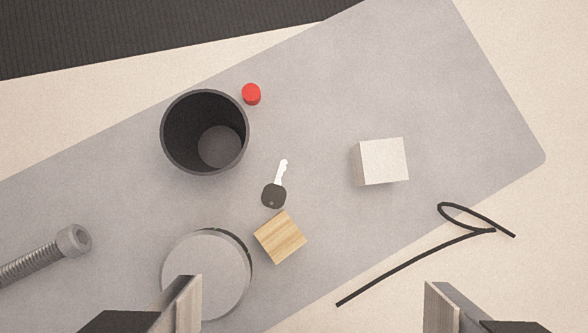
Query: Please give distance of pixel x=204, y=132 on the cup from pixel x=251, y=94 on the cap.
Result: 64 millimeters.
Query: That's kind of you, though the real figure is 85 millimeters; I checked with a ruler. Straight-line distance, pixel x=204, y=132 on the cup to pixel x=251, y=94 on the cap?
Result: 85 millimeters.
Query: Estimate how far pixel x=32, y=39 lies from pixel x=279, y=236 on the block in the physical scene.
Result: 1578 millimeters.
